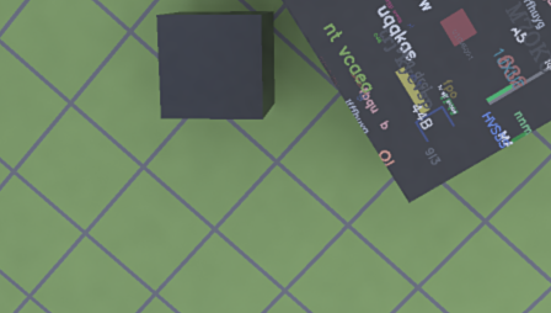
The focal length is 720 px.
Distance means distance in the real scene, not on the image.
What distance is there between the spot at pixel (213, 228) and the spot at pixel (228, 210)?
9 millimeters

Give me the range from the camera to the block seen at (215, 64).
216 millimeters

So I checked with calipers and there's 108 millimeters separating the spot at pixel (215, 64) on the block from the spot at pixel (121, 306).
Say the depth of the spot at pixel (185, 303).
271 millimeters

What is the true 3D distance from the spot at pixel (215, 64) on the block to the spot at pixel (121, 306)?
108 millimeters

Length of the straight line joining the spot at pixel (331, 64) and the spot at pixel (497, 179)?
83 millimeters

